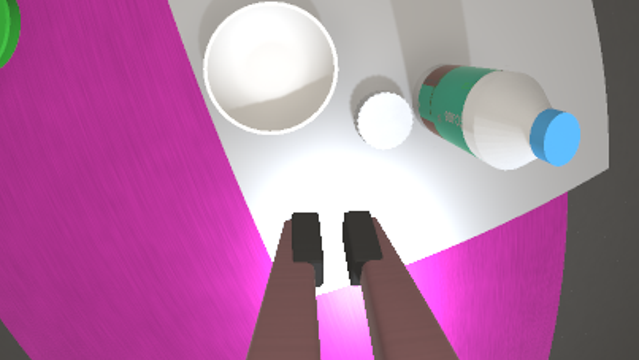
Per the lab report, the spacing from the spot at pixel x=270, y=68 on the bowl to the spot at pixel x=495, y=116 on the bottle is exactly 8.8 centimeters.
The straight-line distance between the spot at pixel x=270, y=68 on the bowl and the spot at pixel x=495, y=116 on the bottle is 8.8 centimeters.
